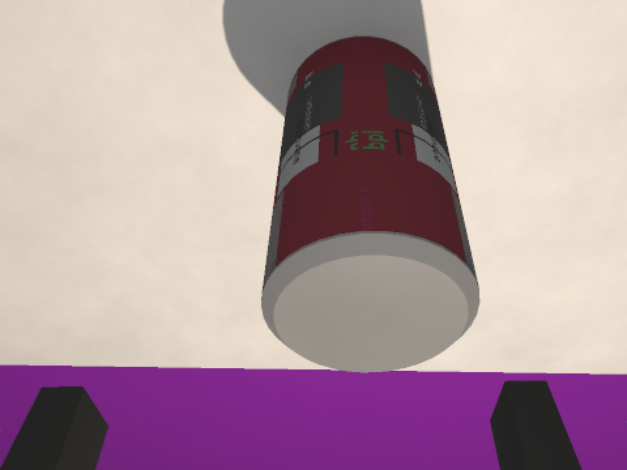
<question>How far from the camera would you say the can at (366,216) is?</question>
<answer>Roughly 15.1 cm</answer>
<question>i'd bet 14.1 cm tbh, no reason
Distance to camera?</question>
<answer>Roughly 15.1 cm</answer>
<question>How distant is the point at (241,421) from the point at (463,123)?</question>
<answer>Roughly 32.8 cm</answer>
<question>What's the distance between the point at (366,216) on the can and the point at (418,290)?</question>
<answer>Roughly 2.6 cm</answer>
